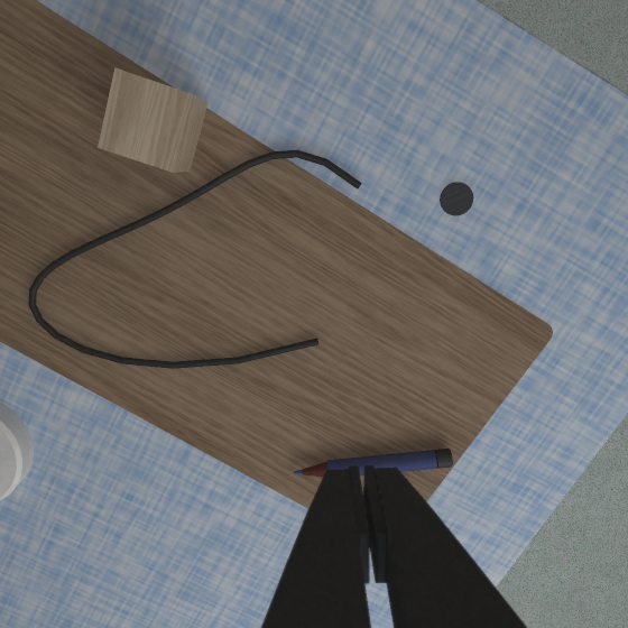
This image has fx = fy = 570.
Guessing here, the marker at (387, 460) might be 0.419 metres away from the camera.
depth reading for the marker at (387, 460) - 0.448 metres.
